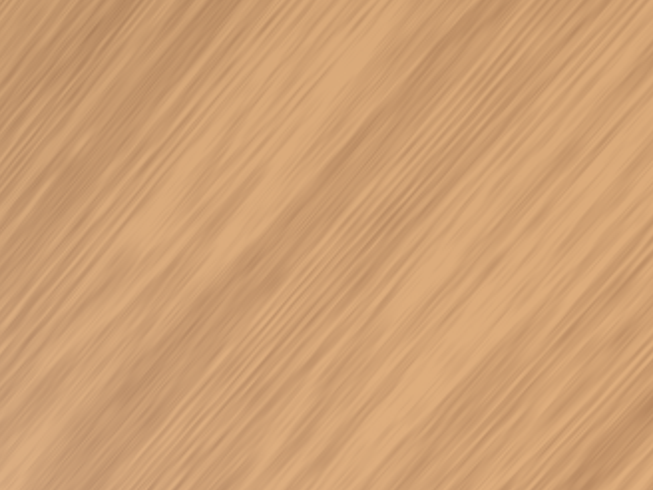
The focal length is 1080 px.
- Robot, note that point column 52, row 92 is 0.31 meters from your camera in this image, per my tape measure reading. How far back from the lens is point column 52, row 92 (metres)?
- 0.31m
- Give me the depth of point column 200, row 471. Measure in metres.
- about 0.287m
